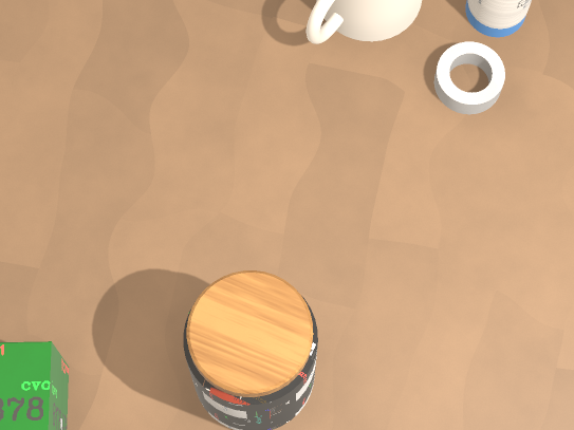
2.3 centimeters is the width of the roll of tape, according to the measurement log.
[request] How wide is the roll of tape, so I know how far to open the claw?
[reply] 2.3 centimeters
